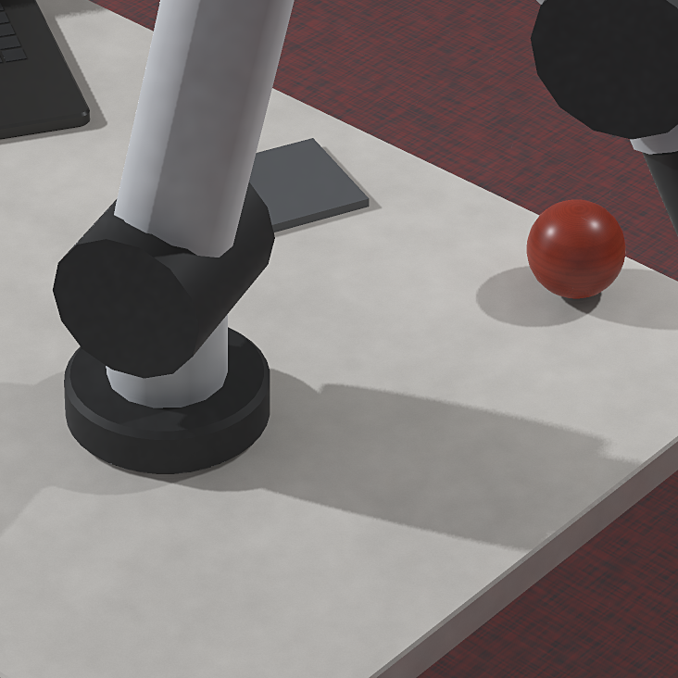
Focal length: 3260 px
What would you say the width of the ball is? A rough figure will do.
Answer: 7 cm
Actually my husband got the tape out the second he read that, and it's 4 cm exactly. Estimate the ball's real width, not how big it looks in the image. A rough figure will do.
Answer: 4 cm
